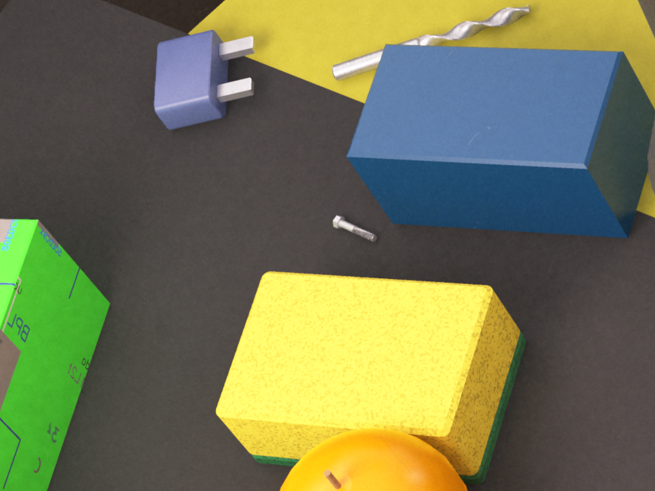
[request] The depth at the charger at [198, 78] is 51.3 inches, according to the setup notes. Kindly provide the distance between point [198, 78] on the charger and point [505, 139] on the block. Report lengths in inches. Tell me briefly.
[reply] Straight line: 7 inches.
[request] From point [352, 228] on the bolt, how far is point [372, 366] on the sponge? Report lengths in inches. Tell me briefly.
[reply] Straight line: 4 inches.
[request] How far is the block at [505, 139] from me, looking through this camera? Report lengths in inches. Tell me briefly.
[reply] The depth is 46.3 inches.
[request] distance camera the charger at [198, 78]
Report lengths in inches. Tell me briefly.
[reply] The depth is 51.3 inches.
